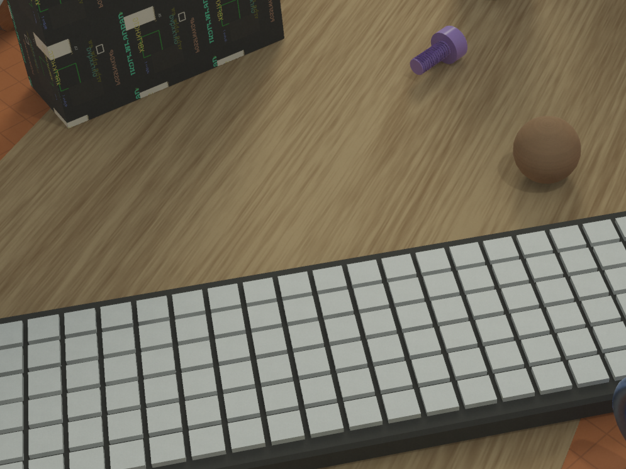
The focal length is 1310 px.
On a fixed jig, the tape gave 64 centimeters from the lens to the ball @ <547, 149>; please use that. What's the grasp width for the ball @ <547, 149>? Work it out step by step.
Depth = 64.0 cm (as stated)
Opposite edges: (522, 173), (571, 125)
Span in the image = √((571 − 522)² + (173 − 125)²) = 69 px
Physical span = depth × span in the image / focal length = 64.0 × 69 / 1310 = 3.4 cm
